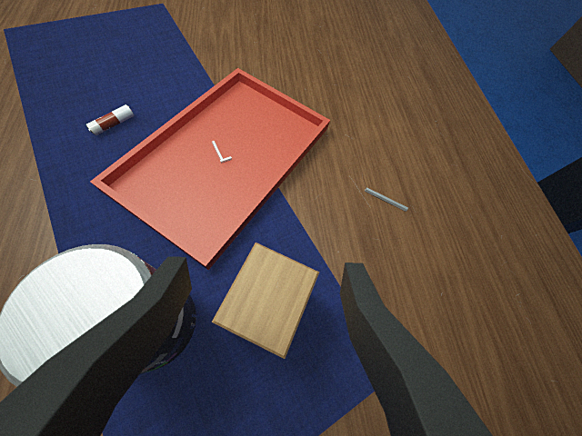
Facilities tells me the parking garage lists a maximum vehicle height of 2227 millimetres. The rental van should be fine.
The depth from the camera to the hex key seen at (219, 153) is 308 millimetres.
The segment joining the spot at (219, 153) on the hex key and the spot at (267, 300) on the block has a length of 198 millimetres.
